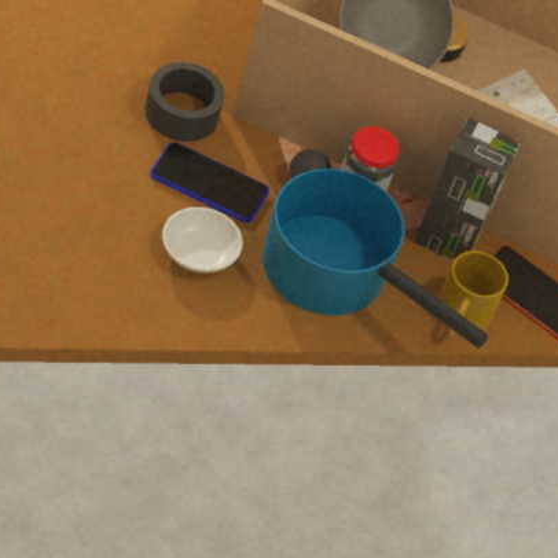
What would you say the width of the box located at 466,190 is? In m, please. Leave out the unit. 0.08
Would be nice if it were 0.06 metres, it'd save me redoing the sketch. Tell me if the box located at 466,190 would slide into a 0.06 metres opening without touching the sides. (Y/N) N
